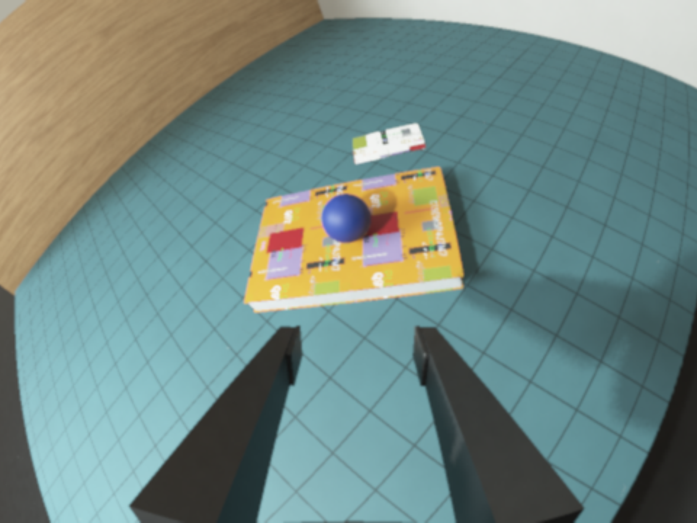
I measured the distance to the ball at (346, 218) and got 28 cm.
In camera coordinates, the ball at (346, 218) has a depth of 28 cm.
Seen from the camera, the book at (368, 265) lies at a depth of 29 cm.
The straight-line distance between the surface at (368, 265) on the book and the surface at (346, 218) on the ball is 4 cm.
